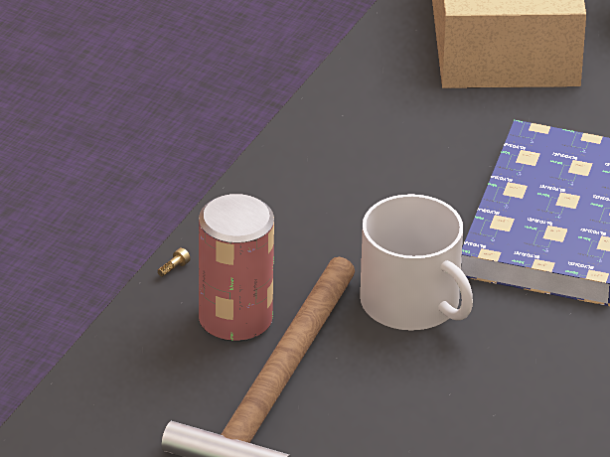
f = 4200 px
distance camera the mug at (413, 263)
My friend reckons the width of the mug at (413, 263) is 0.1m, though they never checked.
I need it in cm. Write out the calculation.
True size ≈ 8.8 cm
Edges: (362, 262), (460, 262)
Apparent size = 460 - 362 = 98 px
Depth = focal length · true size / apparent size = 4200 · 8.8 / 98 = 377.1 cm
